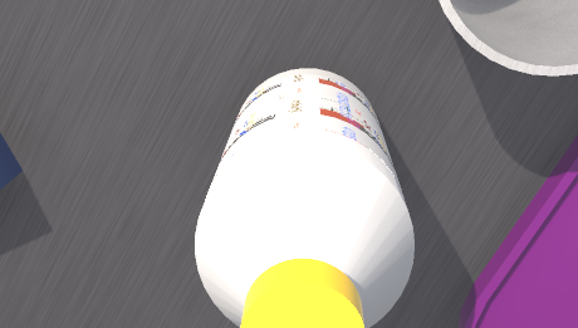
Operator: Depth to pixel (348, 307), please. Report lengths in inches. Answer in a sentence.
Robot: Pixel (348, 307) sits about 7.1 in away.
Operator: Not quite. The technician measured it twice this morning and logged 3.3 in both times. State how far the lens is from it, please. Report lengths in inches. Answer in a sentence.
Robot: That's 3.3 in.
